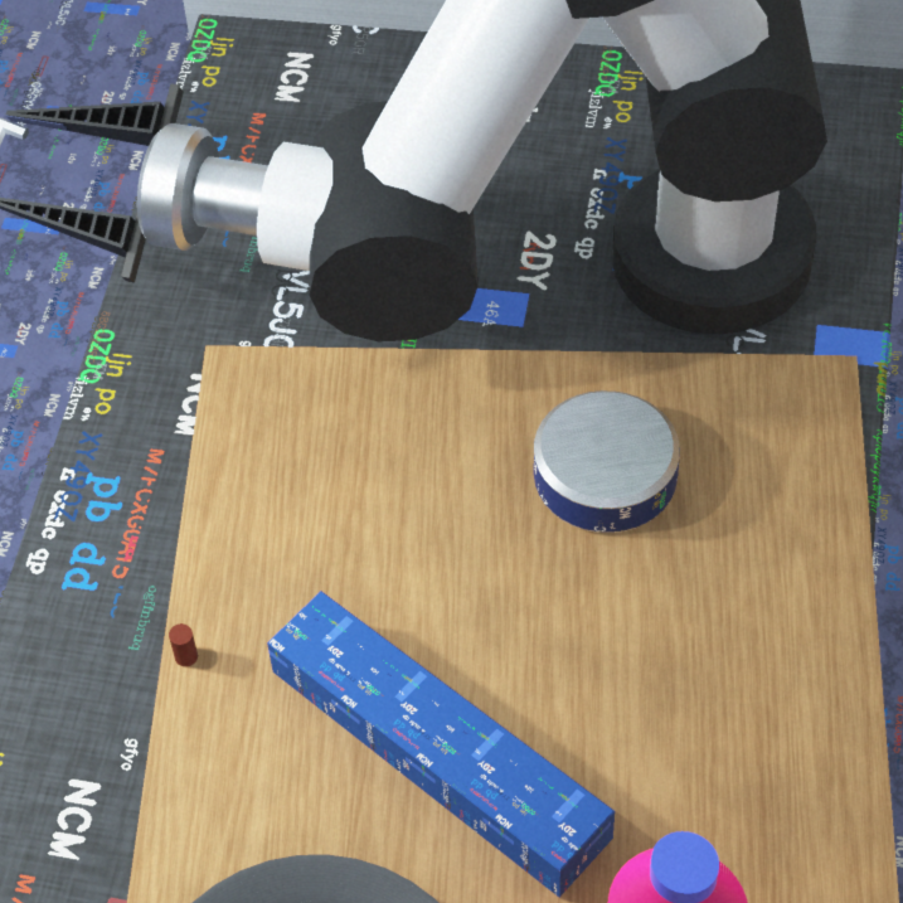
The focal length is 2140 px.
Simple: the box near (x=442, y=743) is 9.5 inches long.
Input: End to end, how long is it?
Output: 9.5 inches
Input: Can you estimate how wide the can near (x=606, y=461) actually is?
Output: about 3.7 inches
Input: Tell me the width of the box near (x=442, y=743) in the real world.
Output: about 2.3 inches
